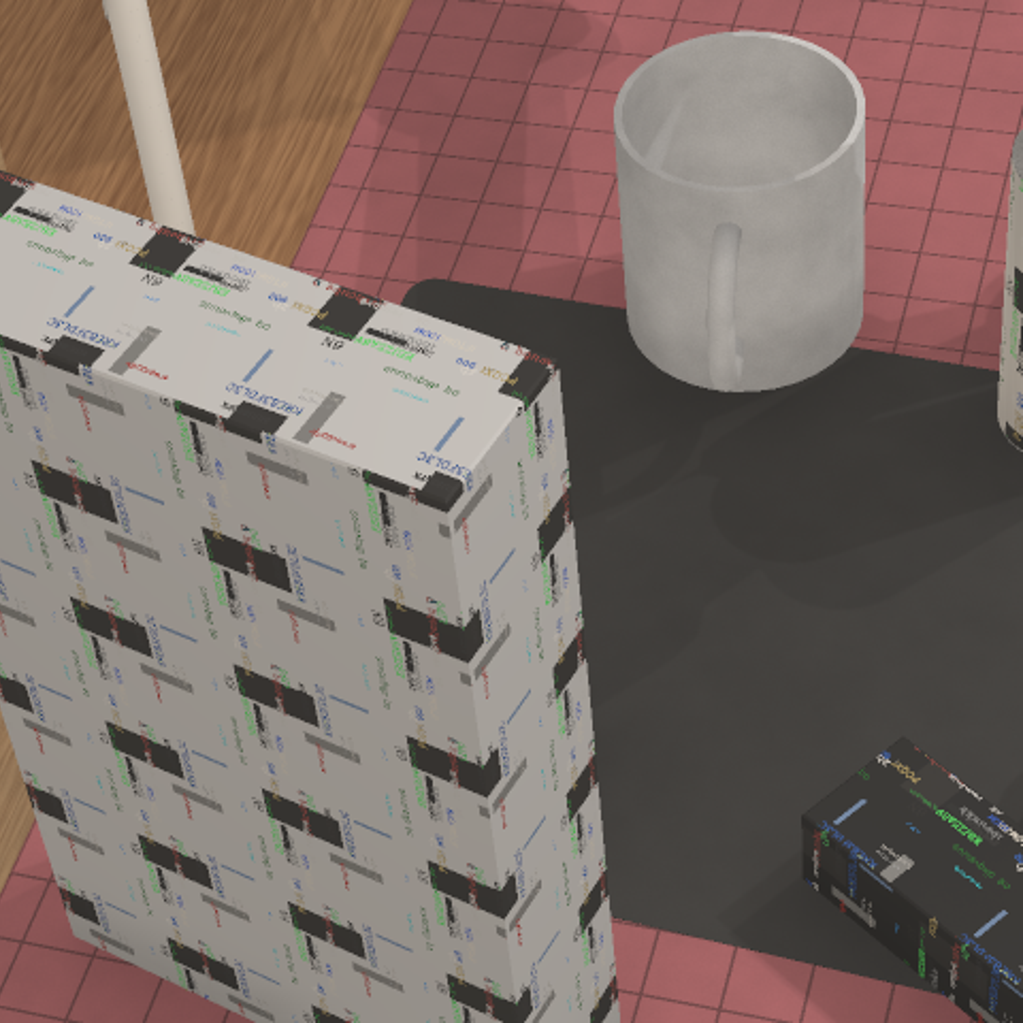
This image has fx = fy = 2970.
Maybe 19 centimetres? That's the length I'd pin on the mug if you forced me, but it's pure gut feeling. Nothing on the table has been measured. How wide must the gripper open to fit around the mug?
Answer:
about 9 centimetres
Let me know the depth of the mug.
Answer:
about 108 centimetres
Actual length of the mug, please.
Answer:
about 13 centimetres
